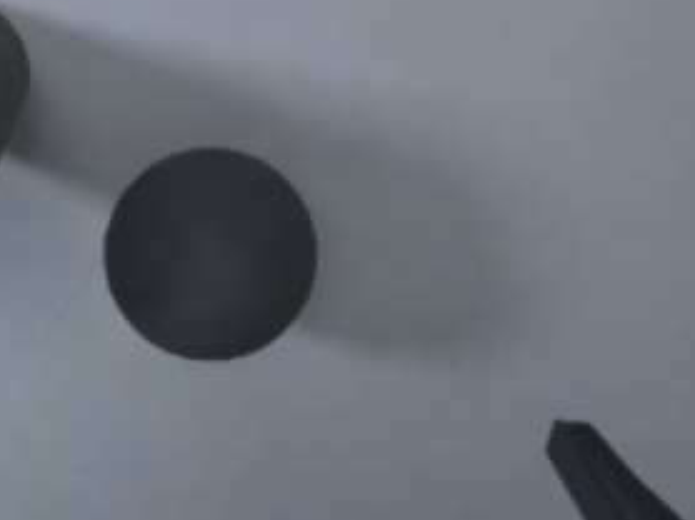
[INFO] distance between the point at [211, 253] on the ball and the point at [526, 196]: 137 mm
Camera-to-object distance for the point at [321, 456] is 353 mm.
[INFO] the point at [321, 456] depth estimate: 353 mm
